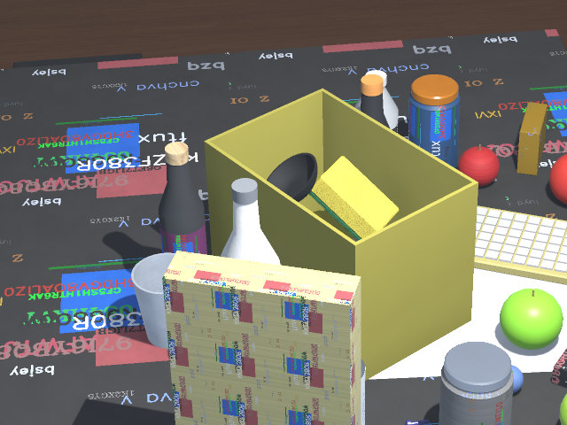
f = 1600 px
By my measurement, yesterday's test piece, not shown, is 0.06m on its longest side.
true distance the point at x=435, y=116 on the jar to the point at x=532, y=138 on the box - 0.15m
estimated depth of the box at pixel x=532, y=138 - 2.34m
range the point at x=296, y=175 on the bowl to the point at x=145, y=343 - 0.29m
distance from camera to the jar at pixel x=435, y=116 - 2.31m
